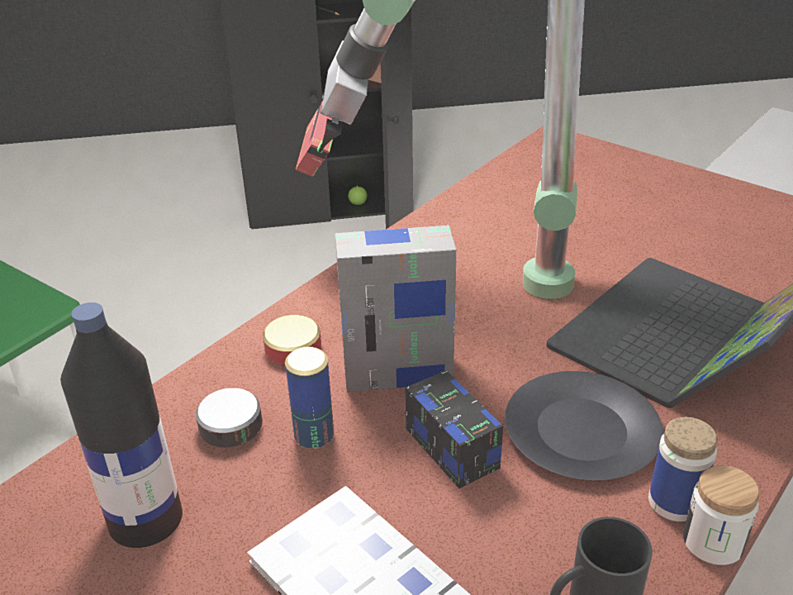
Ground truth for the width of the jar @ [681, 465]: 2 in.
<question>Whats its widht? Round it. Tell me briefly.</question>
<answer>The span of the jar @ [681, 465] from edge to edge is 2 in.</answer>
